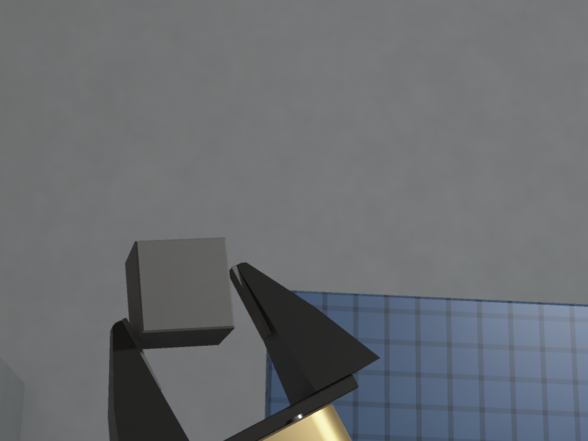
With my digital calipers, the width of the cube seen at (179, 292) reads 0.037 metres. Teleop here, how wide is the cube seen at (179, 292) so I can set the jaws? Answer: 0.037 metres
